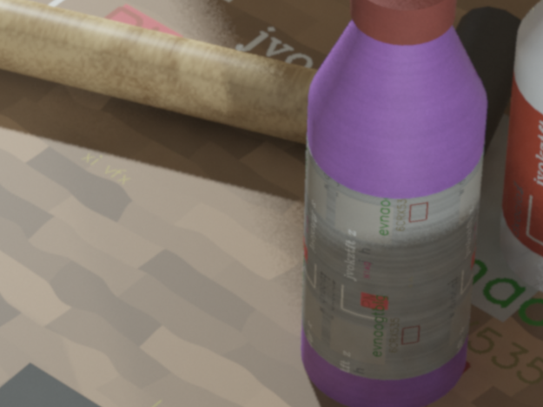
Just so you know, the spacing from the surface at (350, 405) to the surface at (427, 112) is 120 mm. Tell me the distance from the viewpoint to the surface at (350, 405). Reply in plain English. Depth: 1013 mm.
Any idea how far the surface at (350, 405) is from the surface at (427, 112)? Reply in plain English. 120 mm
